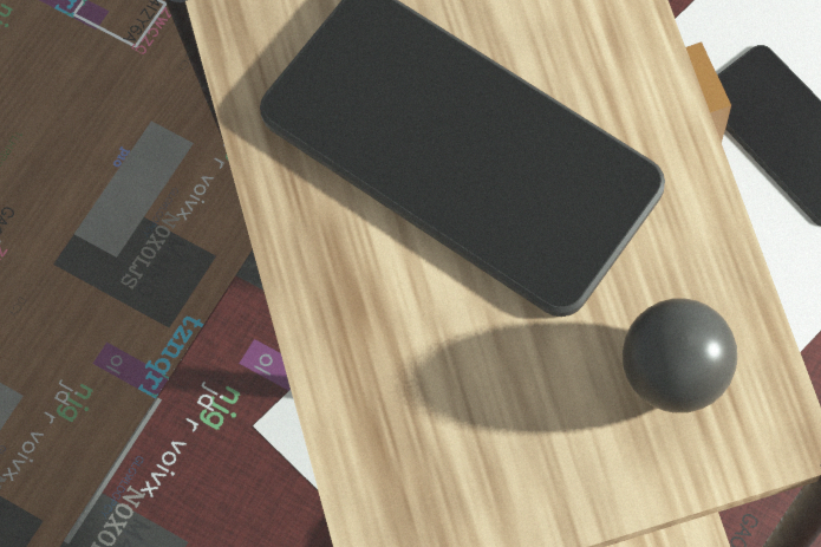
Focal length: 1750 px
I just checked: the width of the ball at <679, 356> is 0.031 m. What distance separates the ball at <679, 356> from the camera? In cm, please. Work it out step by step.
Real span = 3.1 cm (as stated)
Edges: (628, 329), (731, 381)
Span in the image = sqrt((731 - 628)**2 + (381 - 329)**2) = 115 px
Distance from the camera = focal length * real span / span in the image = 1750 * 3.1 / 115 = 47.2 cm
